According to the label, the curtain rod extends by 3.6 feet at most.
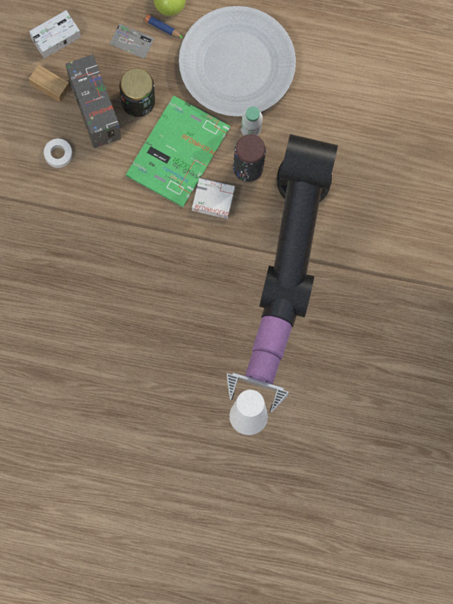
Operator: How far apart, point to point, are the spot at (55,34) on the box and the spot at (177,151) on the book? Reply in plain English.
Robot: Measured point to point, the spot at (55,34) on the box and the spot at (177,151) on the book are 1.2 feet apart.
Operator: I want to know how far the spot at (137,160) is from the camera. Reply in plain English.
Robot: Along the camera's viewing axis, the spot at (137,160) is 11.1 feet out.
